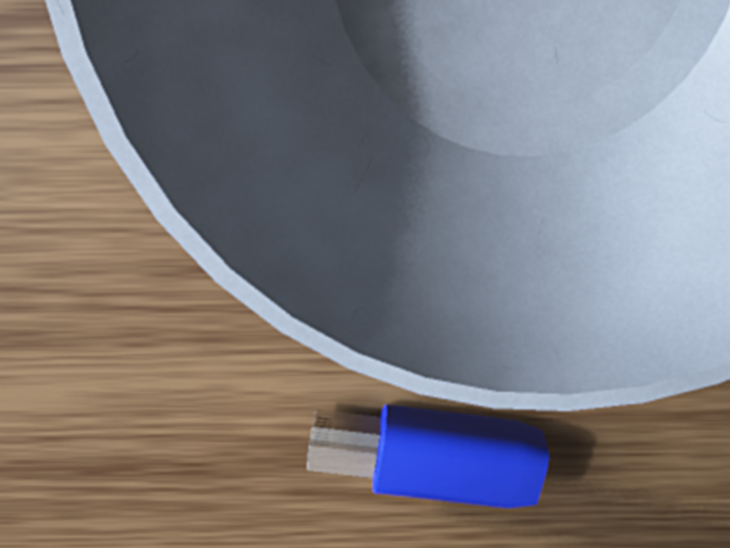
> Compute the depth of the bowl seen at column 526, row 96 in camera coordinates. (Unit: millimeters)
Approximately 122 millimeters.
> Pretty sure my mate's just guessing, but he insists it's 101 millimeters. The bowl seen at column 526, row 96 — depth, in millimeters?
It's roughly 122 millimeters from the lens.
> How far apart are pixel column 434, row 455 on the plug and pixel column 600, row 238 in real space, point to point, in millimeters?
58 millimeters
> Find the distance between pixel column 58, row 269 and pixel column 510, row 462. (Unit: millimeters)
104 millimeters
